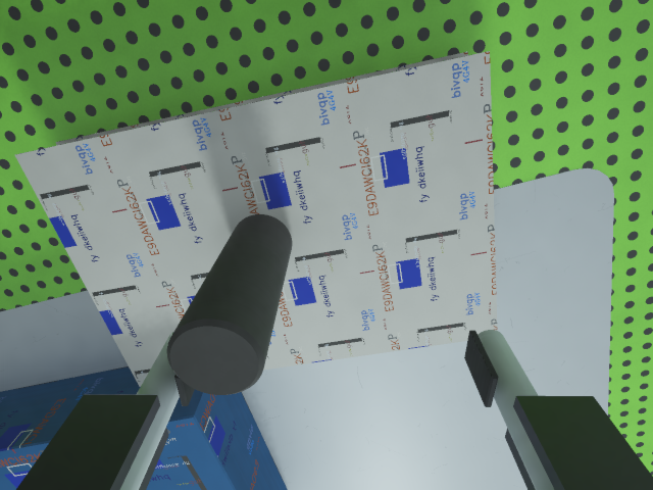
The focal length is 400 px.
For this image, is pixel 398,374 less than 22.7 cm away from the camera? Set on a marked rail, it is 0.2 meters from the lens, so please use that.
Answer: Yes
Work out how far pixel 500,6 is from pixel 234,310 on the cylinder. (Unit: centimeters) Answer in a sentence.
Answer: The direct distance between pixel 234,310 on the cylinder and pixel 500,6 works out to 12.9 cm.
